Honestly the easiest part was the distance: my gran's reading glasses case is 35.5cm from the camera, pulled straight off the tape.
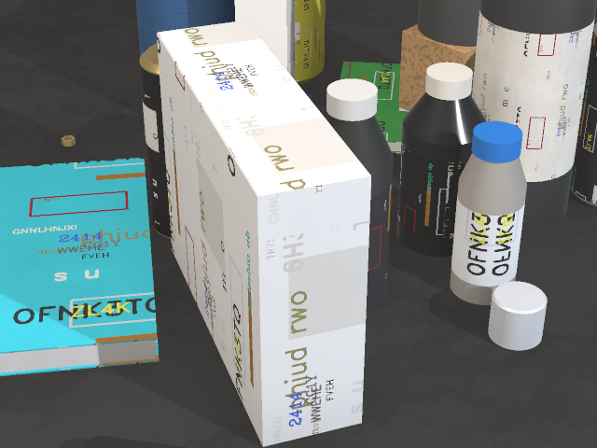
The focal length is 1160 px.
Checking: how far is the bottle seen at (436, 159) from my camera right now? 75.8cm
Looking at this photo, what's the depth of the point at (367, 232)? 58.6cm
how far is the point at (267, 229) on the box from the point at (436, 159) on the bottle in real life 22.5cm
